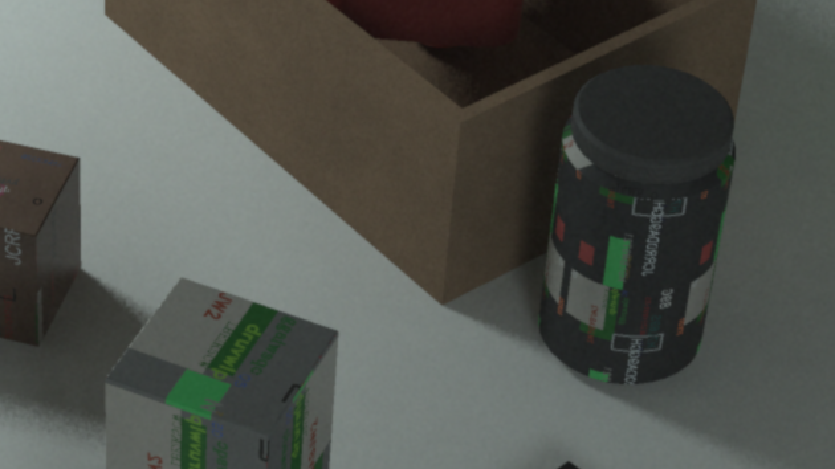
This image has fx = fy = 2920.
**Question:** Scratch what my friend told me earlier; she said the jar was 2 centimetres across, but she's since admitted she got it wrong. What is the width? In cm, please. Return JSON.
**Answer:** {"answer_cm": 8}

